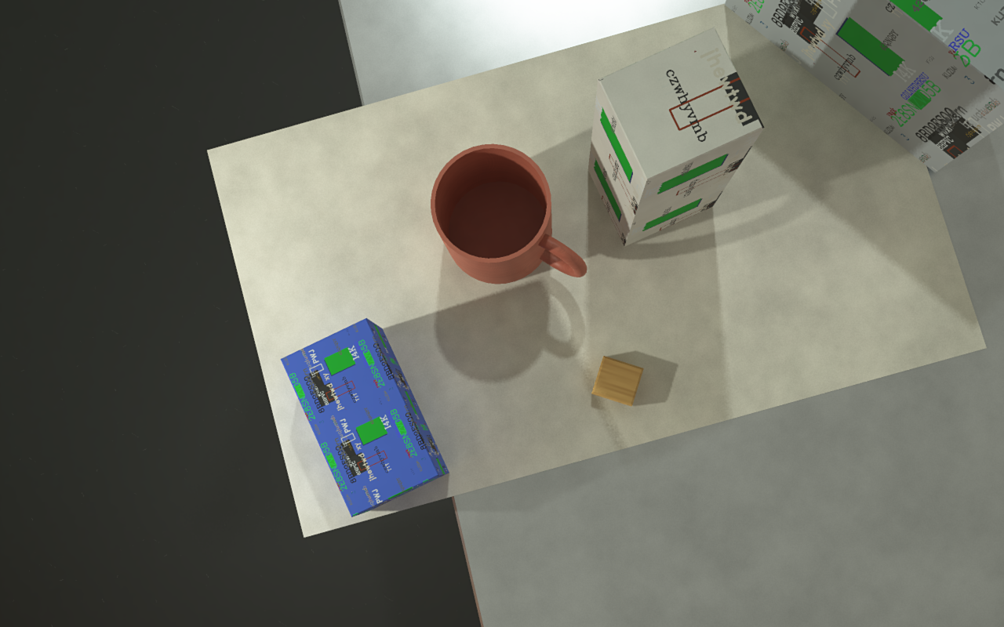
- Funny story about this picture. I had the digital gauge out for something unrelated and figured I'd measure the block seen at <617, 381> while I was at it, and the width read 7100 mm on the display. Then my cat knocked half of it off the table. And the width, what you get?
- I think there's been a mix-up: it looks like 31 mm, not 7100 mm.
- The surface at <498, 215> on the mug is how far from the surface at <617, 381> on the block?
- 158 mm
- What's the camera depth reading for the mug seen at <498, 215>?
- 890 mm
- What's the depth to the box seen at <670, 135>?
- 666 mm
